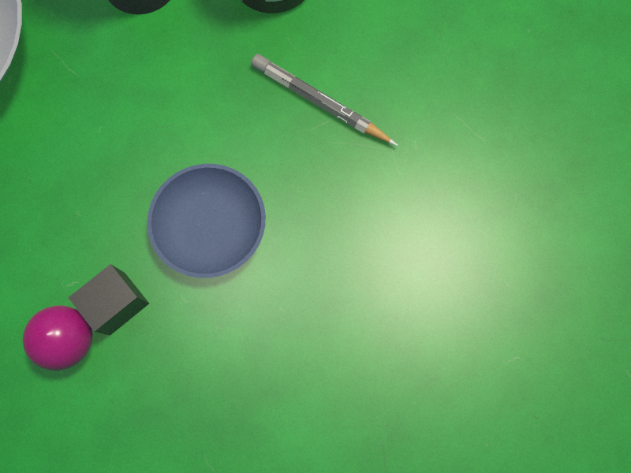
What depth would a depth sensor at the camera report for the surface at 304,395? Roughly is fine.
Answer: ~17 inches
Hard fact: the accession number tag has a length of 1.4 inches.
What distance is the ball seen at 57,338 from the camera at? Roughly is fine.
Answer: ~16 inches
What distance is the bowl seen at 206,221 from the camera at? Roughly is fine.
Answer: ~18 inches
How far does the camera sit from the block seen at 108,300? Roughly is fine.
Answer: ~16 inches
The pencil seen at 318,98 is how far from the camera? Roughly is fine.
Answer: ~18 inches
